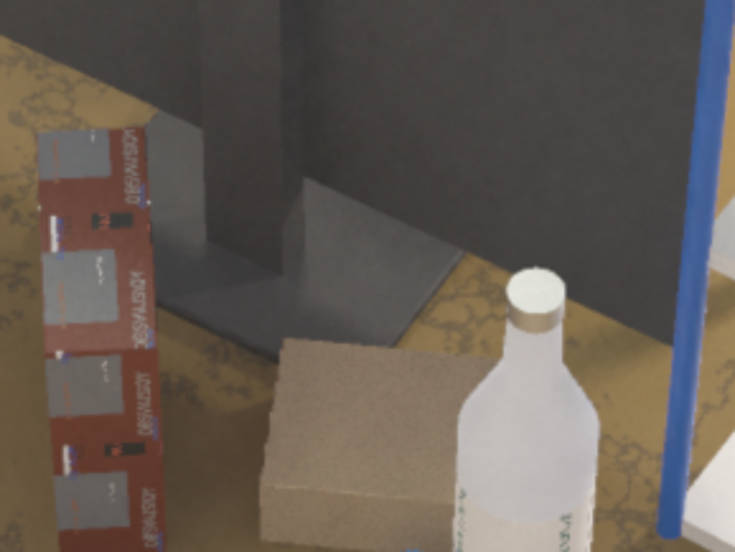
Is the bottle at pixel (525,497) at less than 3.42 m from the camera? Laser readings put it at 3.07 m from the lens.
Yes.
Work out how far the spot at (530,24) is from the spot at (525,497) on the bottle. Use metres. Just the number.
0.33
